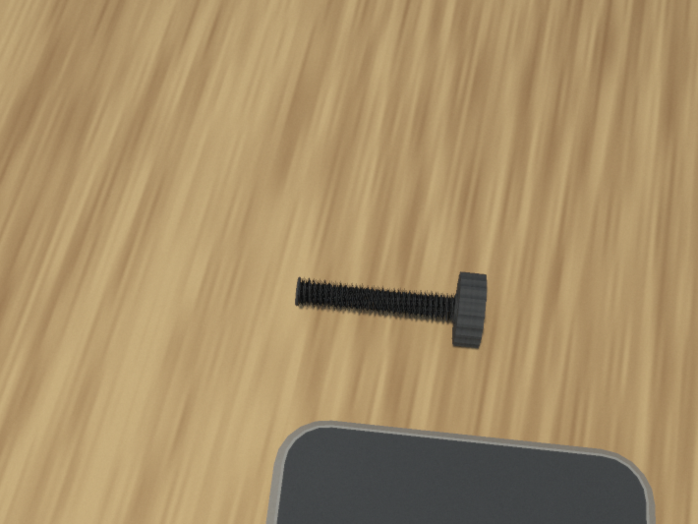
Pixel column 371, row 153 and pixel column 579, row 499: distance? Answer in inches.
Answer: about 3.4 inches
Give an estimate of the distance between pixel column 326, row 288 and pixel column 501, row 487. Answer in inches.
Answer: about 2 inches
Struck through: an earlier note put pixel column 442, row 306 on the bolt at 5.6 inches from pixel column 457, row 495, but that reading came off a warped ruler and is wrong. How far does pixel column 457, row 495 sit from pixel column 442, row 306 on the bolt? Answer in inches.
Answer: about 1.5 inches
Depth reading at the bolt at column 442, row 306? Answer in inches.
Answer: about 9.1 inches
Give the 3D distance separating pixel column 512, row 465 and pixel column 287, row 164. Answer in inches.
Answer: about 3.2 inches
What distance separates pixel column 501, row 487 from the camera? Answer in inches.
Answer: about 8.5 inches
